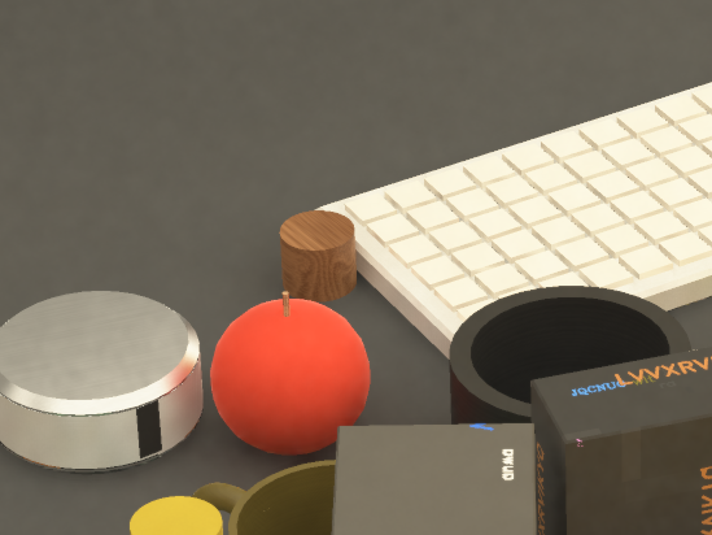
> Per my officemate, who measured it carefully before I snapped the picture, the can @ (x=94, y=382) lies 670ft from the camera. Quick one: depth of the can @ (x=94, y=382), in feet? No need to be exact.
That 670ft doesn't fit this picture. I'd estimate 5ft.
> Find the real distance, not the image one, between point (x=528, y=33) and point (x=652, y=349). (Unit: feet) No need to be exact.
1ft
